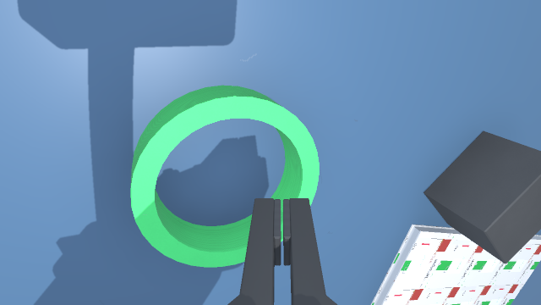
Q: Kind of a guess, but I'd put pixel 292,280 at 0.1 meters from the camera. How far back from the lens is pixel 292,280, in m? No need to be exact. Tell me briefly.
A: Around 0.08 meters.
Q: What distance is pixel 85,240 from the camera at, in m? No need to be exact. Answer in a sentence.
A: I'd say 0.16 meters.
